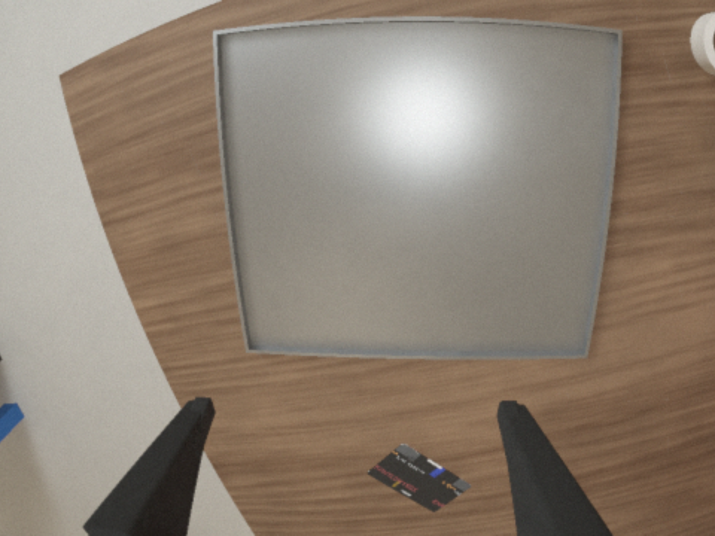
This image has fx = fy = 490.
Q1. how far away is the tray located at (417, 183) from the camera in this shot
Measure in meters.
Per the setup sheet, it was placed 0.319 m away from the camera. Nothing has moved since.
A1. 0.319 m

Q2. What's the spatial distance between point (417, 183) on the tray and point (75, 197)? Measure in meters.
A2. approximately 1.288 m

